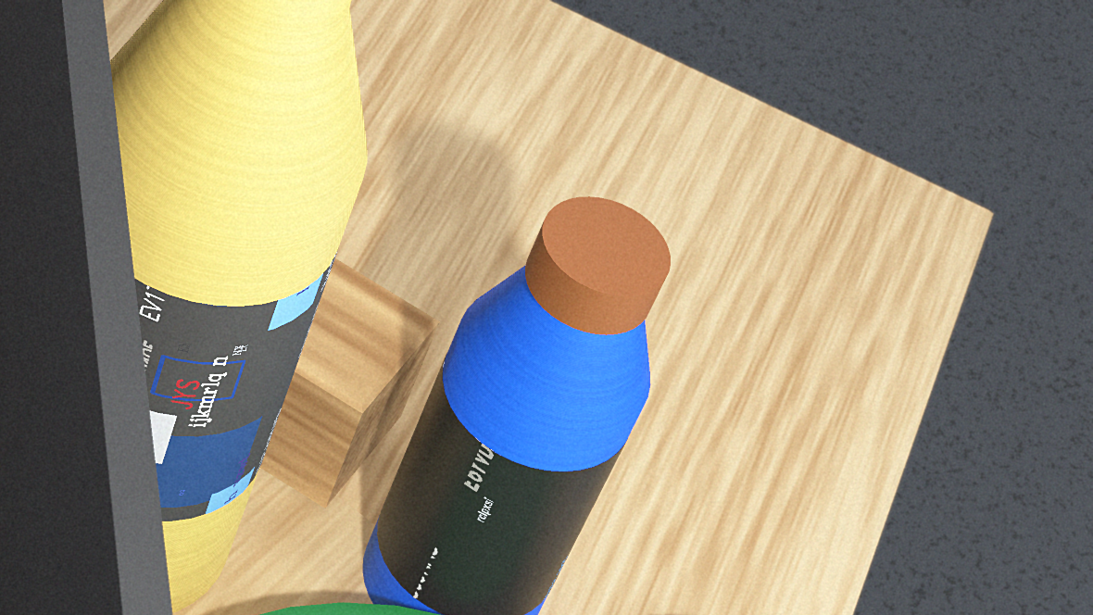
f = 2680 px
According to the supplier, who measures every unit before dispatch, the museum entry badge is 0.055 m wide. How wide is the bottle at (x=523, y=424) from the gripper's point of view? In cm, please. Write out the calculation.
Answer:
Depth ≈ 62.3 cm
Opposite edges: (436, 377), (618, 455)
Size in the image = √((618 - 436)² + (455 - 377)²) = 198 px
True size = depth × size in the image / focal length = 62.3 × 198 / 2680 = 4.6 cm
